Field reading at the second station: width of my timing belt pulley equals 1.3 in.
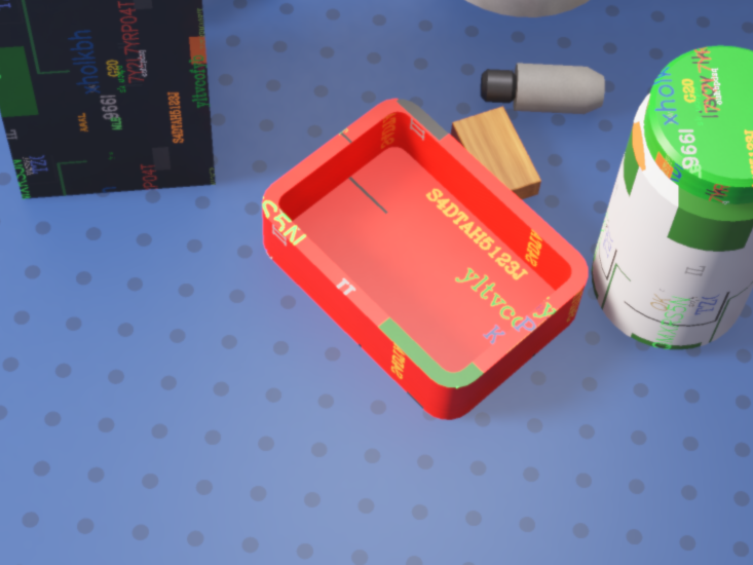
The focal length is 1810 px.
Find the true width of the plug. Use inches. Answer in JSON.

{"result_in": 0.7}

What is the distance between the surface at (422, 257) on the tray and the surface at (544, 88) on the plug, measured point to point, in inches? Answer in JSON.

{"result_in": 3.4}

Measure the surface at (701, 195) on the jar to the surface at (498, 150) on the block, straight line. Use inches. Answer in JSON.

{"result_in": 5.5}

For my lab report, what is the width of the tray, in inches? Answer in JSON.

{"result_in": 4.5}

